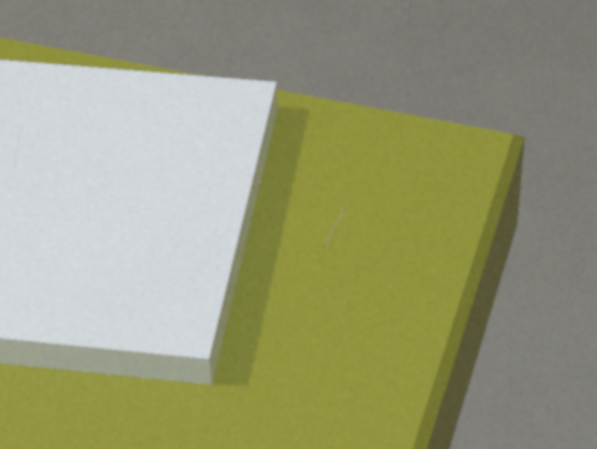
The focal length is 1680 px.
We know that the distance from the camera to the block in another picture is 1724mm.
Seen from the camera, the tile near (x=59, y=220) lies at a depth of 307mm.
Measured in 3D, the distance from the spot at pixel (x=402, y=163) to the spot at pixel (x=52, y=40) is 1028mm.
